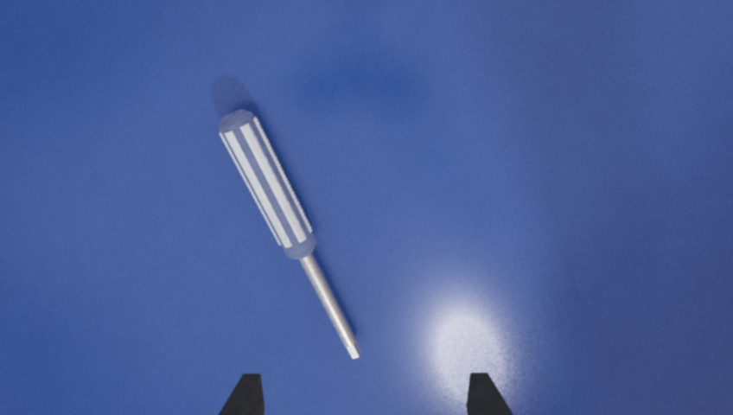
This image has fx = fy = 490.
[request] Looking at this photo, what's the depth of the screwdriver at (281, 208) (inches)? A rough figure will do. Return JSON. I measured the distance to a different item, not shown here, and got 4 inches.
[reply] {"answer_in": 9}
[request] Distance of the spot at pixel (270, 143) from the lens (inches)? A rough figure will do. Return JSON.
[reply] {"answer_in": 9}
